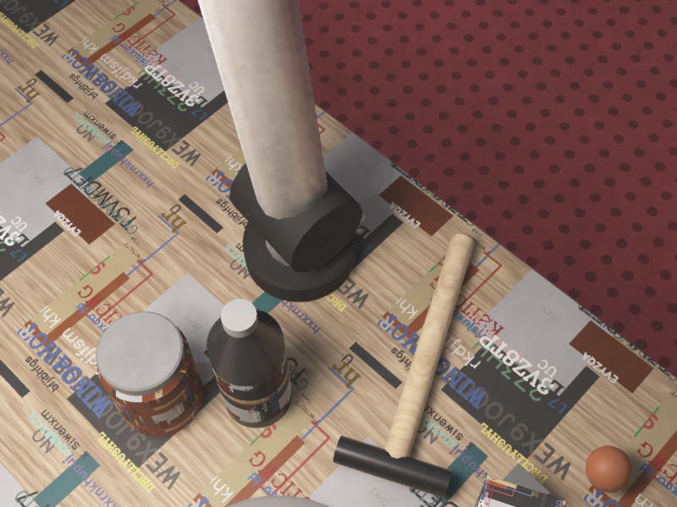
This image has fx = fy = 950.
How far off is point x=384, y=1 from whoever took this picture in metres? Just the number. 2.281
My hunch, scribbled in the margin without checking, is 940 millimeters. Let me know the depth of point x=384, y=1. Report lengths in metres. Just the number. 2.281
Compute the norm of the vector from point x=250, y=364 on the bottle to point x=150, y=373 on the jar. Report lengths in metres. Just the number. 0.092
